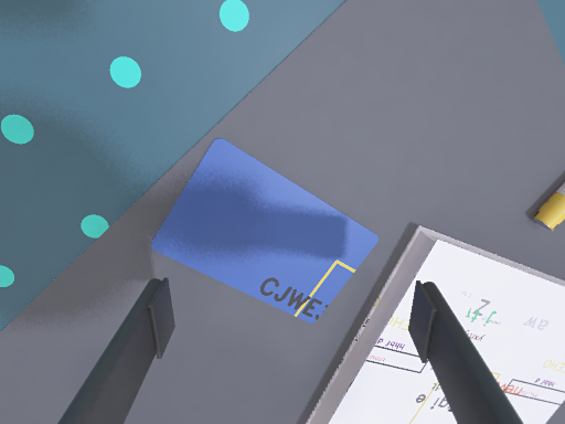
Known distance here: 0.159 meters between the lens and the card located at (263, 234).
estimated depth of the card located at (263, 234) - 0.159 meters.
